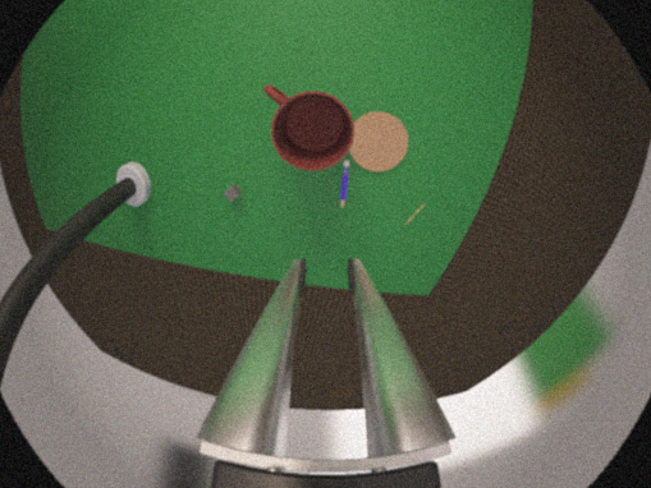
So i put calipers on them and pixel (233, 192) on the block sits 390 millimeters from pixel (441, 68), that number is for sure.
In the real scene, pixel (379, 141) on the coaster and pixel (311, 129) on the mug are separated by 103 millimeters, point to point.
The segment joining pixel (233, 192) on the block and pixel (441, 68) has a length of 390 millimeters.
